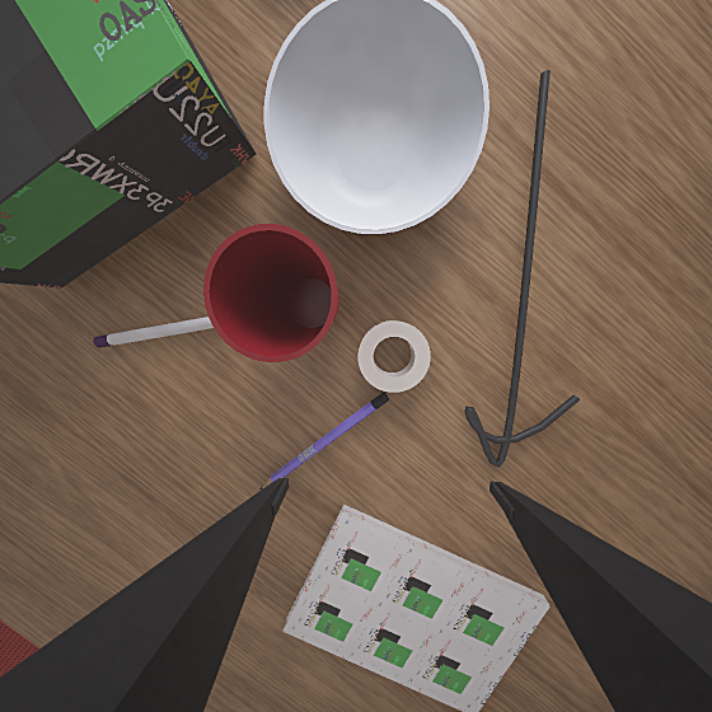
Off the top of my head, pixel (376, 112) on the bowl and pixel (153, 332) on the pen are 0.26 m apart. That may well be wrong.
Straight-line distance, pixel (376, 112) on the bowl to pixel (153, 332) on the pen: 0.24 m.
